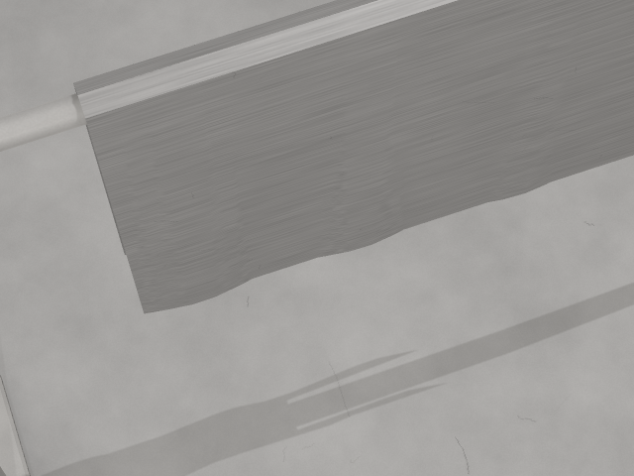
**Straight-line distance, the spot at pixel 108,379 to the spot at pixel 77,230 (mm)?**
104 mm

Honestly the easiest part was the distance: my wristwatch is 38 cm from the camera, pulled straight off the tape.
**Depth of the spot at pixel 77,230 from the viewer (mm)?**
1072 mm

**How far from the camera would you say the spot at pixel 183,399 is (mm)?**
1023 mm

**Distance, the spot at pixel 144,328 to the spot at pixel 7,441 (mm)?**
110 mm

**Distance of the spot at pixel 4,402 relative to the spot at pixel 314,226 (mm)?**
325 mm

